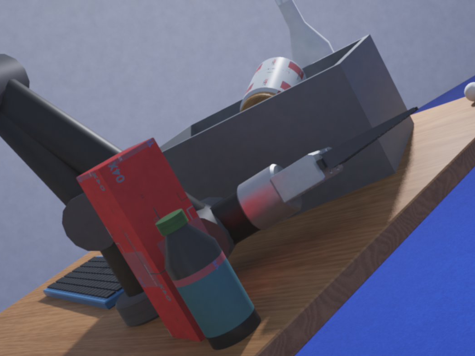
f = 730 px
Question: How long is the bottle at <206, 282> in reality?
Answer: 143mm

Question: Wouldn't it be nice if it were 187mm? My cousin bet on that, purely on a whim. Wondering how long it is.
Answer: 143mm

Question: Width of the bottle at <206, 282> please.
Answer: 56mm

